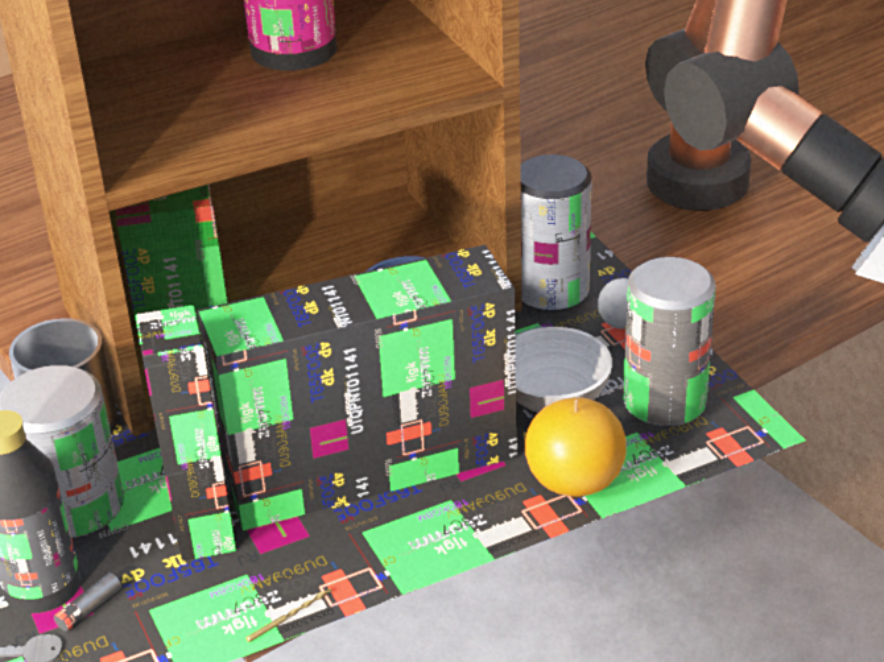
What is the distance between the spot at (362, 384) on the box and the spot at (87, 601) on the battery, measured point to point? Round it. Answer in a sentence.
That's roughly 24 centimeters.
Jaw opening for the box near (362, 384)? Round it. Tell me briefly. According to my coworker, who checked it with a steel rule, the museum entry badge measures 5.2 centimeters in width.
About 22 centimeters.
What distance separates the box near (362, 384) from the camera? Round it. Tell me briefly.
118 centimeters, roughly.
